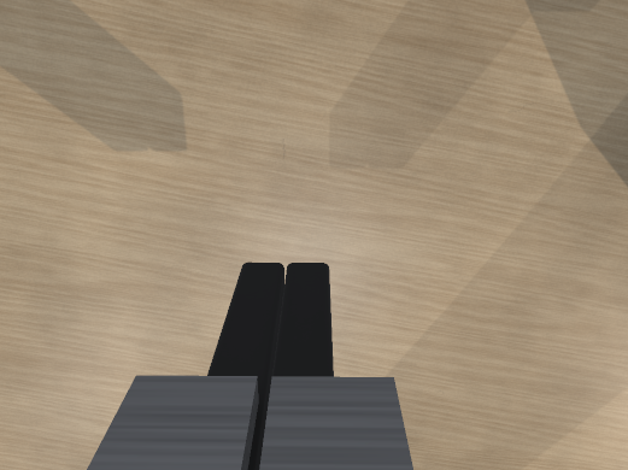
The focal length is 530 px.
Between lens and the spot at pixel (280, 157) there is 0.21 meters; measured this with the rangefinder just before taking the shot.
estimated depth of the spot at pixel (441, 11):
0.19 meters.
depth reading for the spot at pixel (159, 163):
0.21 meters.
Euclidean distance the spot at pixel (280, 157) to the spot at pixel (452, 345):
0.12 meters.
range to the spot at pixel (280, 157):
0.21 meters.
